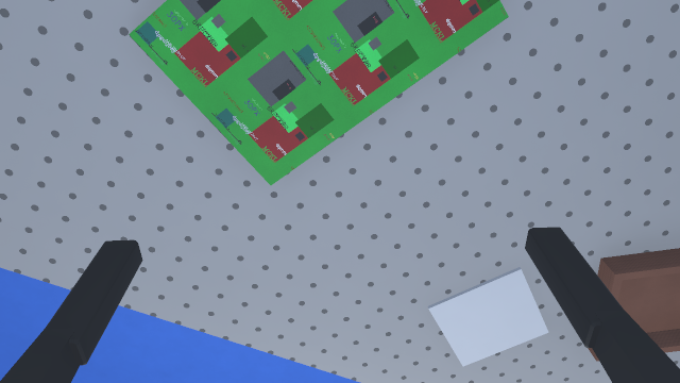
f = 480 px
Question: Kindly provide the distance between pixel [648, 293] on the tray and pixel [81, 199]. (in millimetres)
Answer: 465

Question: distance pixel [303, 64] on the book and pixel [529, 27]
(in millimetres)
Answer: 145

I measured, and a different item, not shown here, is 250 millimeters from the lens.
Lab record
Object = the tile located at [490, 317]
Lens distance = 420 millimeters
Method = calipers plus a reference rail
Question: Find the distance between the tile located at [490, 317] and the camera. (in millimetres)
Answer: 420

